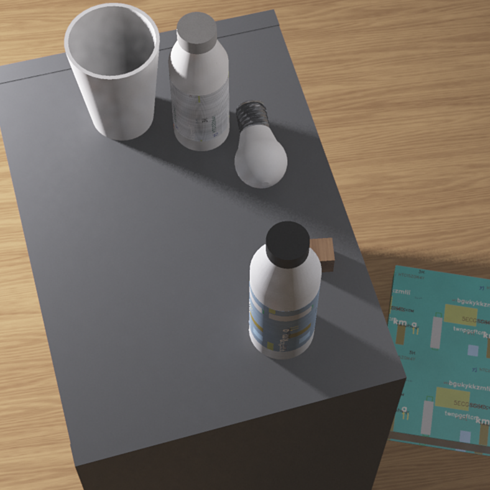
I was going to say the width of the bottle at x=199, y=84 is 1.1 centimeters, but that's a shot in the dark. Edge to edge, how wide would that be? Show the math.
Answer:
Depth ≈ 96.8 cm
Edges: (169, 83), (228, 79)
Size in pixels = sqrt((228 - 169)^2 + (83 - 79)^2) = 59 px
Focal length ≈ 1240 px
True size = depth * size in pixels / focal length = 96.8 * 59 / 1240 = 4.6 cm
